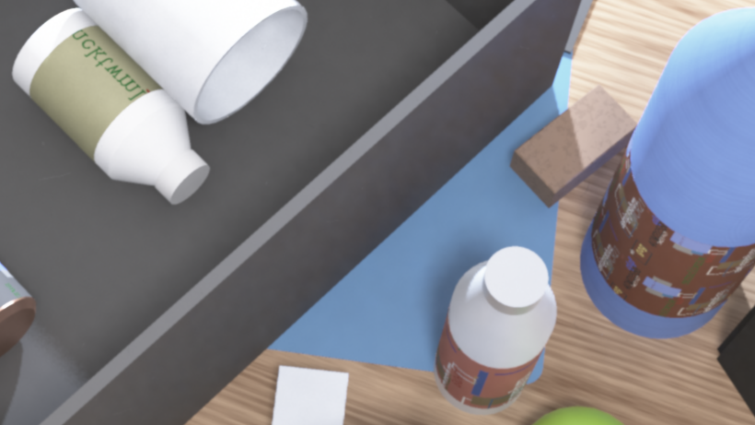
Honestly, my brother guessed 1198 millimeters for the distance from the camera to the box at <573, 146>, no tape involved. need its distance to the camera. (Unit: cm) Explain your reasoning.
True size ≈ 3.8 cm
Opposite edges: (553, 120), (594, 171)
Apparent size = √((594 - 553)² + (171 - 120)²) = 65 px
Focal length ≈ 1620 px
Depth = focal length · true size / apparent size = 1620 · 3.8 / 65 = 94.7 cm
